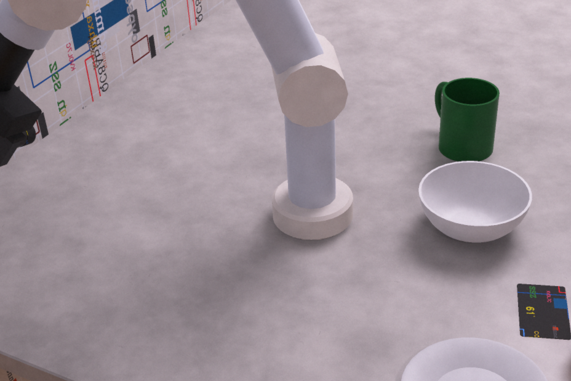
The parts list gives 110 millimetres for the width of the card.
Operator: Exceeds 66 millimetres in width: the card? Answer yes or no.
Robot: yes
